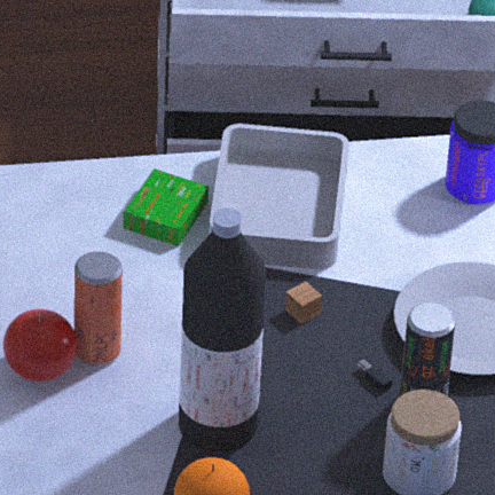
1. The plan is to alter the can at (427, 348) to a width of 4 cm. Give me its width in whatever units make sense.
5 cm
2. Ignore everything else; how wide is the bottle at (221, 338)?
9 cm
